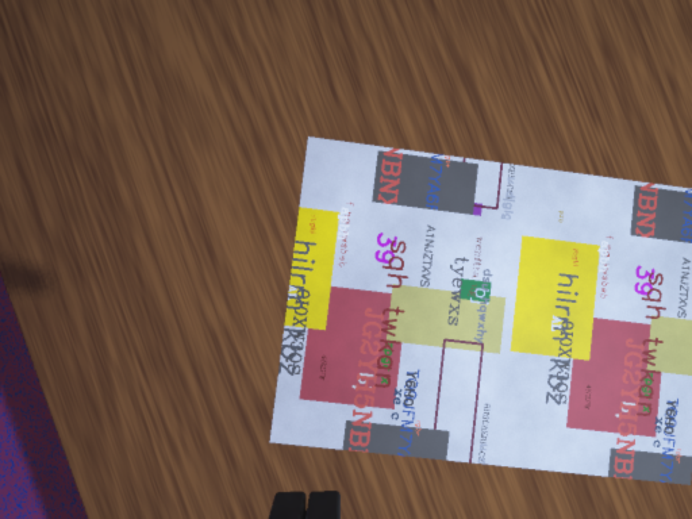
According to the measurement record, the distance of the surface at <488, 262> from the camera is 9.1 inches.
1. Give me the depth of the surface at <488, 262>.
9.1 inches
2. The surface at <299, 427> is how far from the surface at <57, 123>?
7.6 inches
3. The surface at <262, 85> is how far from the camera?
9 inches
